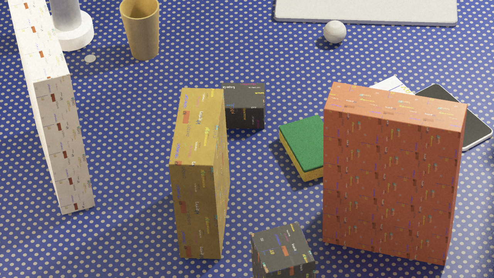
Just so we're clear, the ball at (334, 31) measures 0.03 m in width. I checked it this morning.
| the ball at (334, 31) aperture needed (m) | 0.03 |
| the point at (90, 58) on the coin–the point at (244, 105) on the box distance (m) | 0.25 |
